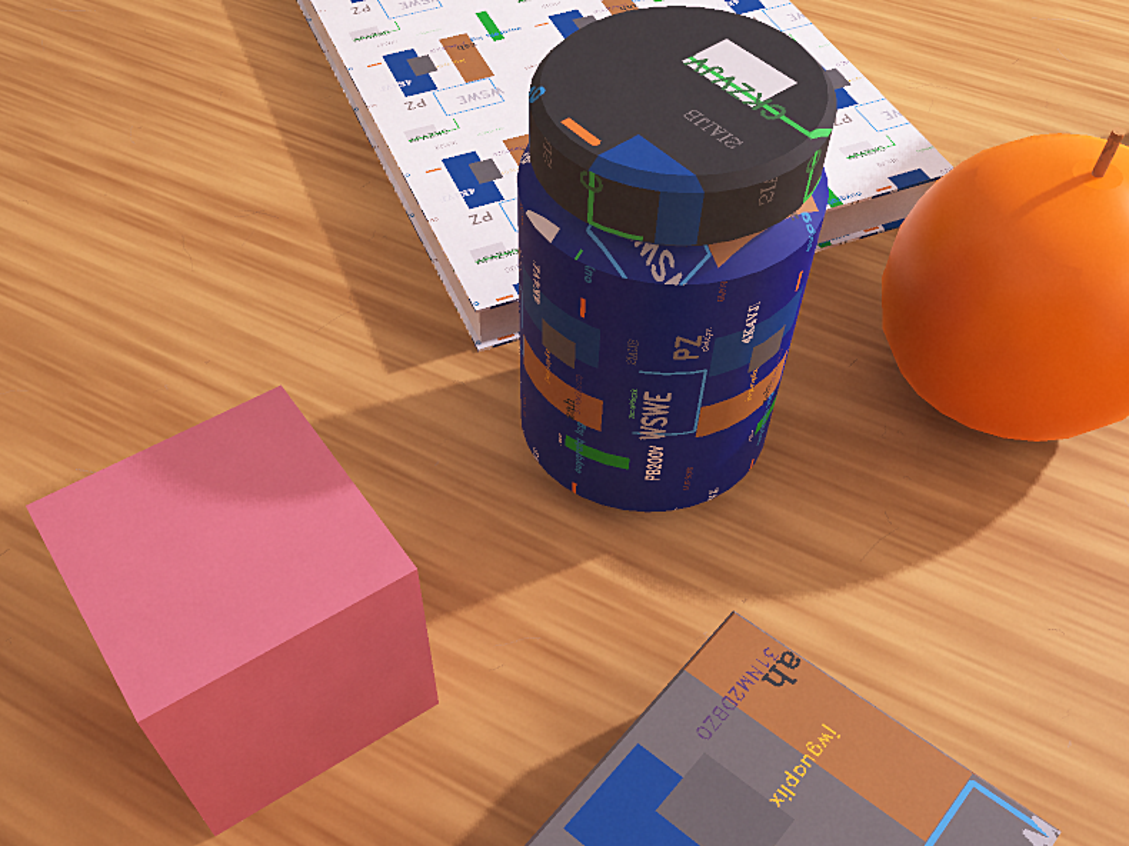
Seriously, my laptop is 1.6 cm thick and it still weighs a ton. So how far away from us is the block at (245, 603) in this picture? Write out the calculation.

Real size ≈ 5.2 cm
Opposite edges: (114, 674), (389, 532)
Apparent size = sqrt((389 - 114)^2 + (674 - 532)^2) = 309 px
Focal length ≈ 1110 px
Distance = focal length * real size / apparent size = 1110 * 5.2 / 309 = 18.7 cm
